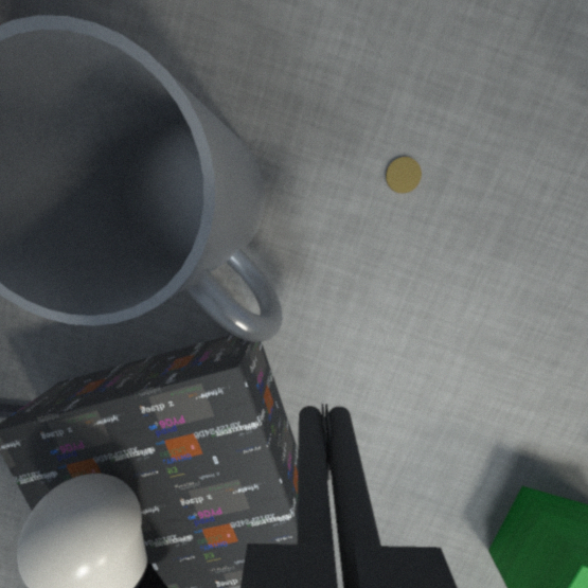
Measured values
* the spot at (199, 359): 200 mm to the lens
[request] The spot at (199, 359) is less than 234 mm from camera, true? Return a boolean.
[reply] True
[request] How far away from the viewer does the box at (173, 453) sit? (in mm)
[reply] That's 187 mm.
